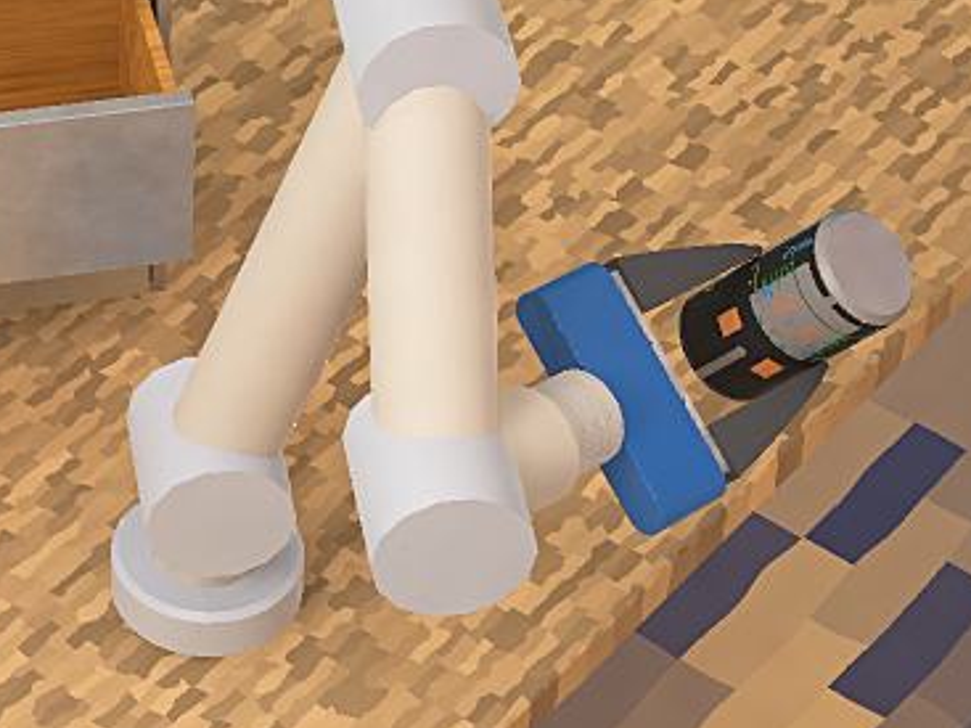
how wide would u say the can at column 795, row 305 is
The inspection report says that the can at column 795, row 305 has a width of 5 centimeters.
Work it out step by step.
True size ≈ 5.0 cm (from the question)
There's nothing to calculate: the width is 5.0 cm.
